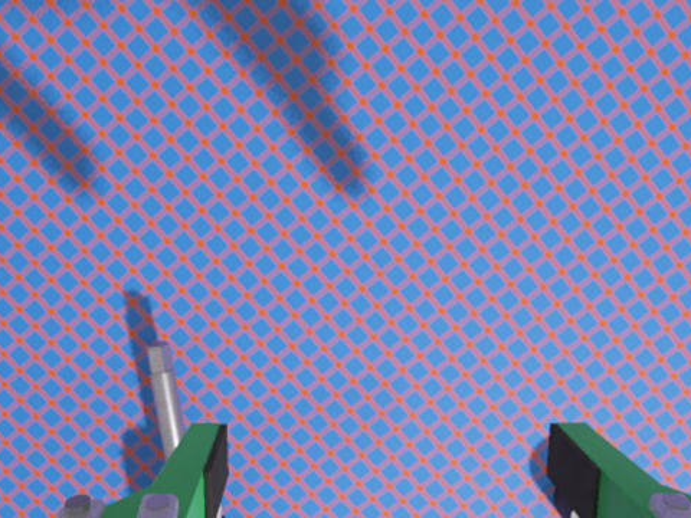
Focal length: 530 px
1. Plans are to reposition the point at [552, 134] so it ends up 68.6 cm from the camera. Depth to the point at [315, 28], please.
18.9 cm
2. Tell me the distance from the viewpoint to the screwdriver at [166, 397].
19 cm
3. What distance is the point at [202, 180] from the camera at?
19.6 cm
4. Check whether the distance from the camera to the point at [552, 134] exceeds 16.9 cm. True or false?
true
